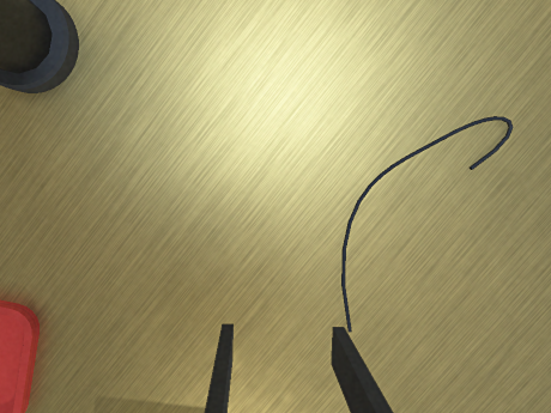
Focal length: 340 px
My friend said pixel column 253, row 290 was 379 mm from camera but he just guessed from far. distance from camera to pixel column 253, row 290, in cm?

Roughly 33.4 centimeters.

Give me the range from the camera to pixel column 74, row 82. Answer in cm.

Roughly 29.8 centimeters.

